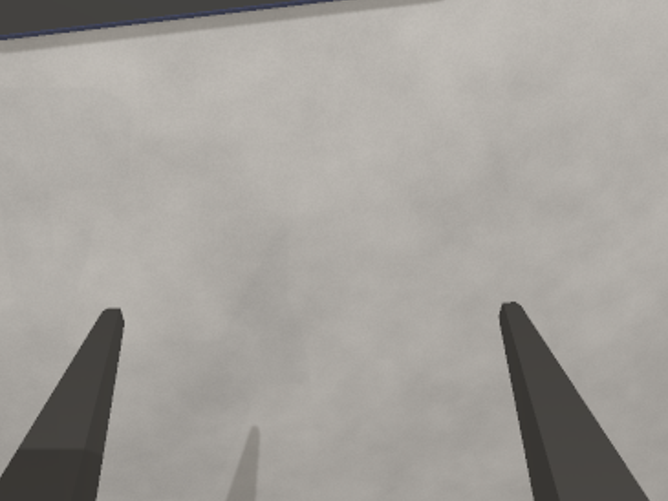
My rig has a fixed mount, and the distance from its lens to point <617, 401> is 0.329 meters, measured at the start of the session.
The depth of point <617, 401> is 0.329 meters.
